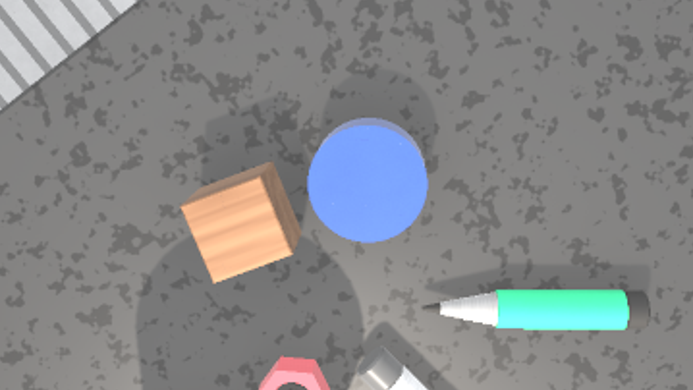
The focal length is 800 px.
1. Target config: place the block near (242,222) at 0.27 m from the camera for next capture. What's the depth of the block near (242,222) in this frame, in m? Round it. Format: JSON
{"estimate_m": 0.3}
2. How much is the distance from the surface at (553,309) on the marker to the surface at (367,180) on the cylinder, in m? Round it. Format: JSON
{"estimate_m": 0.09}
